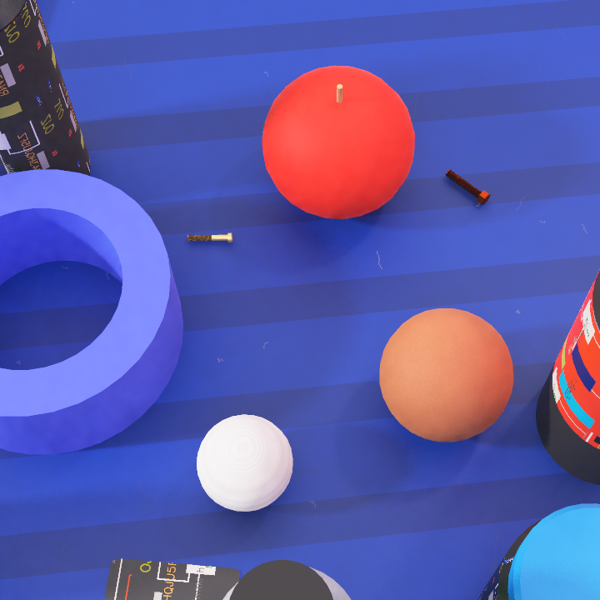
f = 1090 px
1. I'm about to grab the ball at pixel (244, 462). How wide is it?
0.039 meters
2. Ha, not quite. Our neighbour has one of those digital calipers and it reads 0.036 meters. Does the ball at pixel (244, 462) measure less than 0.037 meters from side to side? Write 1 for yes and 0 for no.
1
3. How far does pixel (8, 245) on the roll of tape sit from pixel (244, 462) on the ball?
0.143 meters
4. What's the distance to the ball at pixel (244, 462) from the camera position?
0.405 meters
